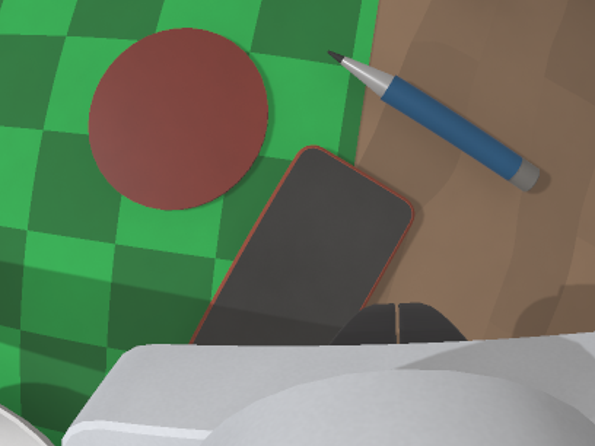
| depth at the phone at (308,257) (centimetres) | 26.1 |
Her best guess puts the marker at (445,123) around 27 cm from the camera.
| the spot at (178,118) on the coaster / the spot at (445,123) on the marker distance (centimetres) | 14.5 |
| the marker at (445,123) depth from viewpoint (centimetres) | 25.8 |
